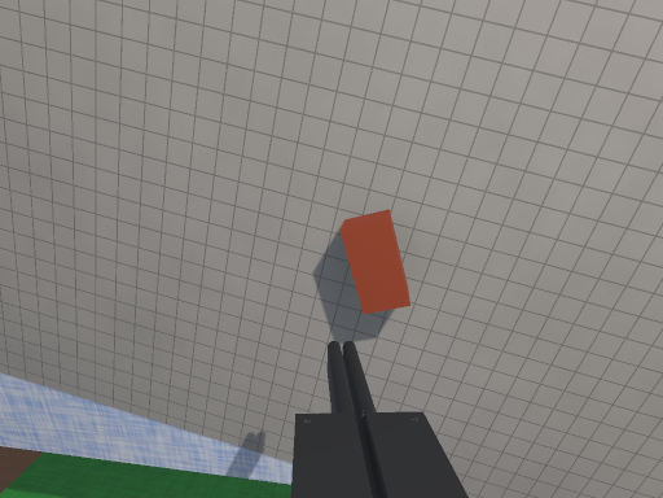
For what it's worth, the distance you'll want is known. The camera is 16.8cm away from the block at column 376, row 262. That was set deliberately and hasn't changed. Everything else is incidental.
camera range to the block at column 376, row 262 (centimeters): 16.8
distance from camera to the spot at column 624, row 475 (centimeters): 20.8
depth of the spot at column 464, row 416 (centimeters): 21.1
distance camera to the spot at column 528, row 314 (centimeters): 18.5
